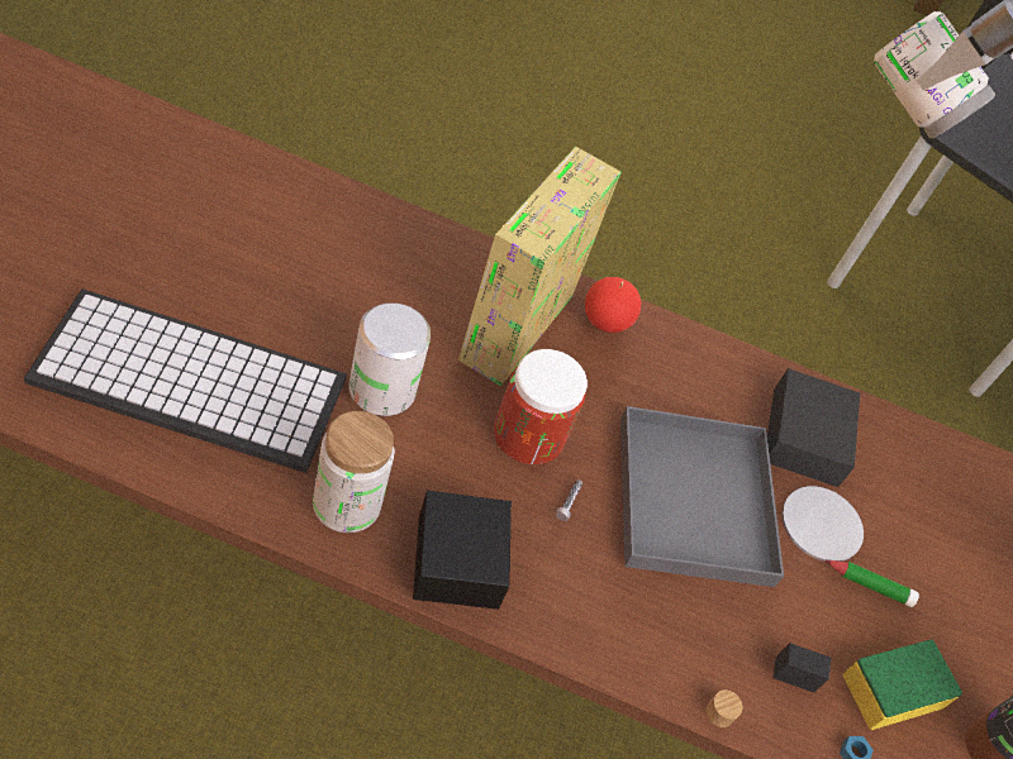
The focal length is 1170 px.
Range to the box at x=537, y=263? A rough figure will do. 117 cm
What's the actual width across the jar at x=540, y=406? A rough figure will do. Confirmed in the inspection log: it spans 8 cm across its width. 8 cm
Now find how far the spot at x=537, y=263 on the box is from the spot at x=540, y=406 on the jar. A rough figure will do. 15 cm
